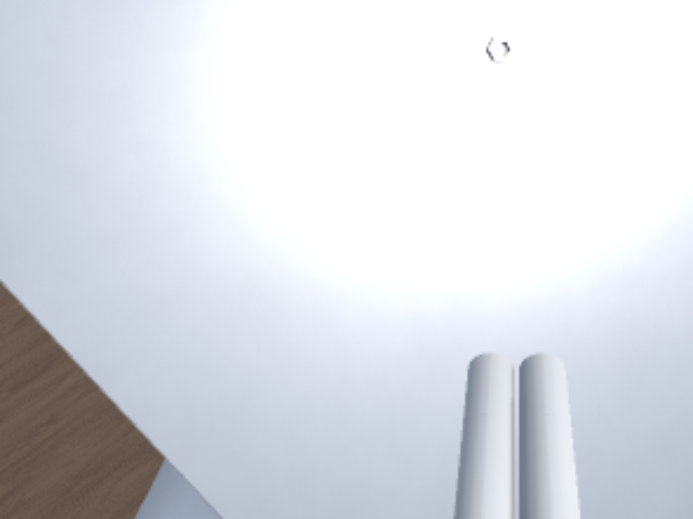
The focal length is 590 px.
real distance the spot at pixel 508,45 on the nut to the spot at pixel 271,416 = 0.279 m
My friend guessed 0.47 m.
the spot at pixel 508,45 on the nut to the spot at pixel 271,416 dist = 0.279 m
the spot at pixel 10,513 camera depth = 1.213 m
